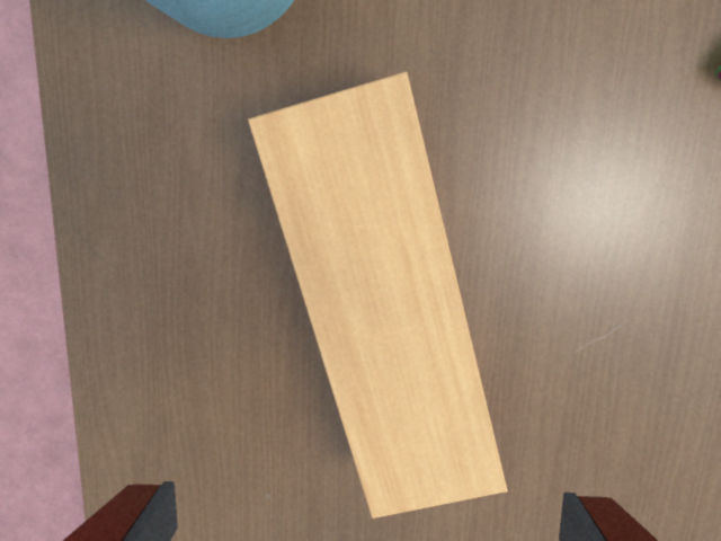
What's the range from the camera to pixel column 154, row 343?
248 mm
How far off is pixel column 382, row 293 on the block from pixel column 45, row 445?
1210 mm
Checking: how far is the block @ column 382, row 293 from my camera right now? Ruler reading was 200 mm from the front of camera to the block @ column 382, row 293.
200 mm
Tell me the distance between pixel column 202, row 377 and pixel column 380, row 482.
111 mm
